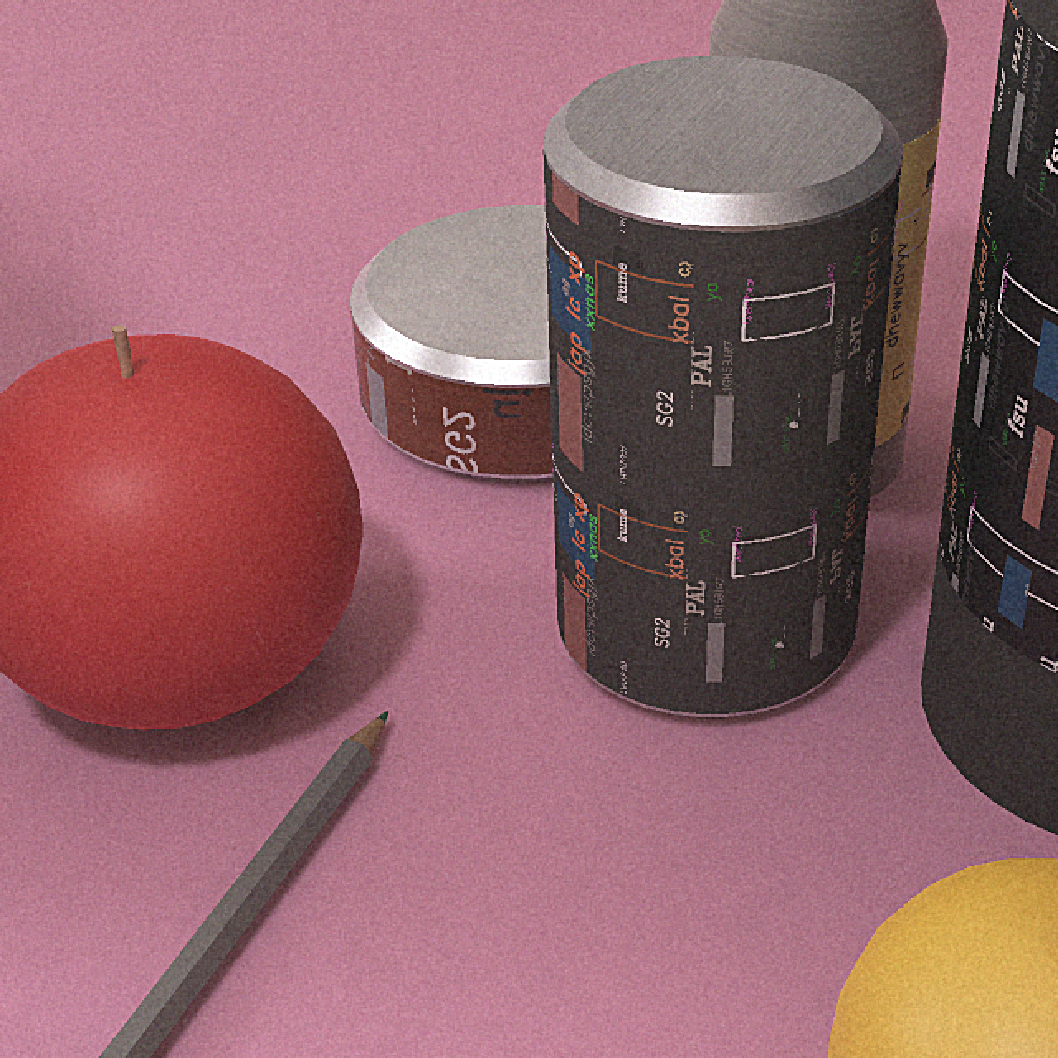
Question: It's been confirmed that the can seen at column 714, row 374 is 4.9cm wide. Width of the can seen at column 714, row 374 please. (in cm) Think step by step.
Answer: True size = 4.9 cm (as stated)
Answer: 4.9 cm
